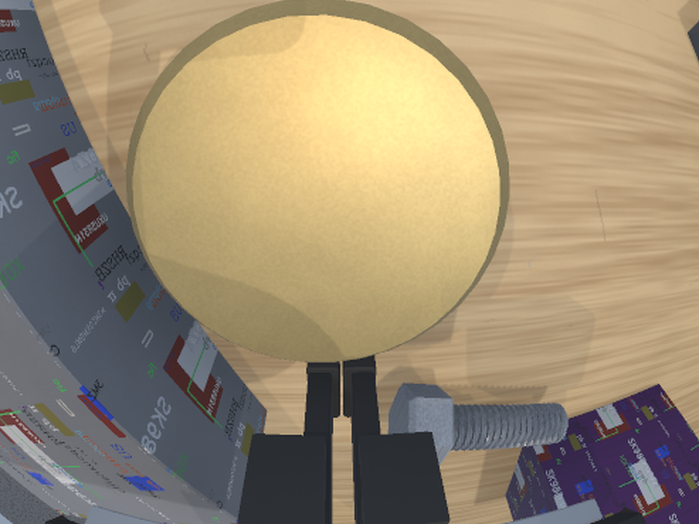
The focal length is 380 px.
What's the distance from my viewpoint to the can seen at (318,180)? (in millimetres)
Around 70 millimeters.

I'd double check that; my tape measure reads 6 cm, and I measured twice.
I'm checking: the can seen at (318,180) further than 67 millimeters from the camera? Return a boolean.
False

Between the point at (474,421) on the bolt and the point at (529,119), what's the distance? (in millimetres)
Around 95 millimeters.

